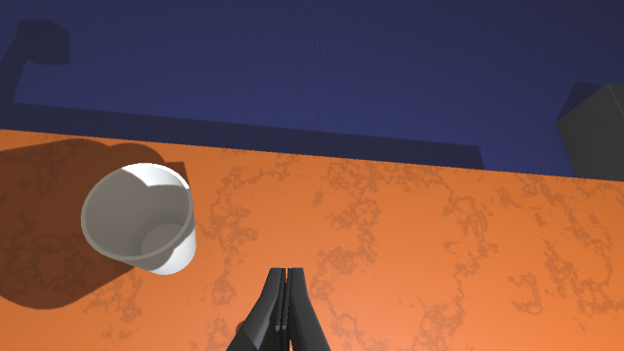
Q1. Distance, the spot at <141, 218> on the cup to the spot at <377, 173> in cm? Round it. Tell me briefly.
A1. Close to 28 centimeters.

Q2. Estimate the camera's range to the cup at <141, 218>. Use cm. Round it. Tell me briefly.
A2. About 35 centimeters from the camera.

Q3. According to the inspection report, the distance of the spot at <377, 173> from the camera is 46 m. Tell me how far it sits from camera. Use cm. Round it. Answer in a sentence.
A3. About 46 centimeters, going by the photo. Is 46 m a typo?

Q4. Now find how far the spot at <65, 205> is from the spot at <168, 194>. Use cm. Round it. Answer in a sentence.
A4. I'd say 14 centimeters.

